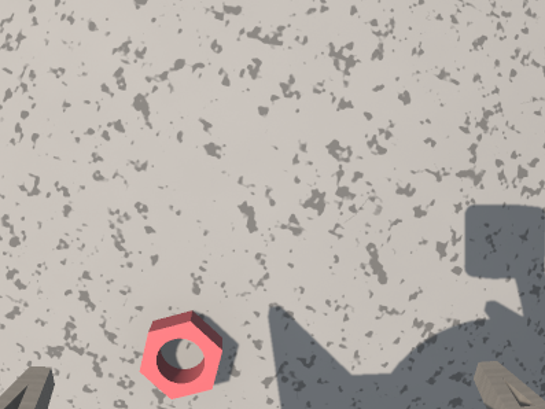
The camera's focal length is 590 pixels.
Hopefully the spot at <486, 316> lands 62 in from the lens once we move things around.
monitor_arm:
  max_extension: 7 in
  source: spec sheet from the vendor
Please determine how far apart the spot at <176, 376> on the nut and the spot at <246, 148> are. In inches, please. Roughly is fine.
about 4 in

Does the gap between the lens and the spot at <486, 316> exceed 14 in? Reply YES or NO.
NO

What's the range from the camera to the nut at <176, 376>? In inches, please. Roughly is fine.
about 10 in

